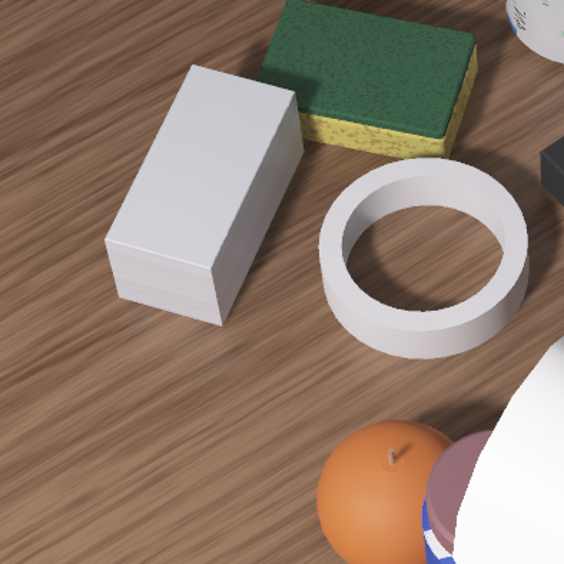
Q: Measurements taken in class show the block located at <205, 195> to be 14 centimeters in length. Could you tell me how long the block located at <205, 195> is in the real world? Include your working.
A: Actual size = 14.0 cm, as given
Answer: 14.0 cm
